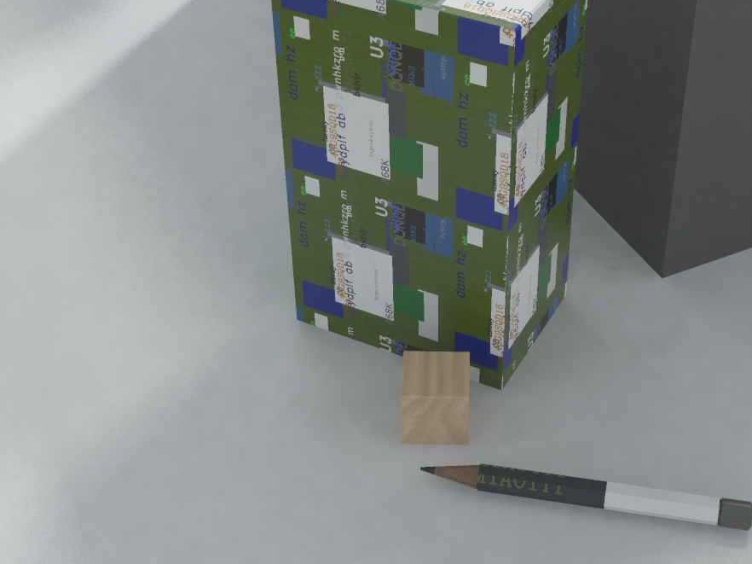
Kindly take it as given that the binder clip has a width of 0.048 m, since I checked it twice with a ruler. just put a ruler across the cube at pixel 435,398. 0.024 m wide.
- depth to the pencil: 0.497 m
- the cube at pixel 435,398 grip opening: 0.024 m
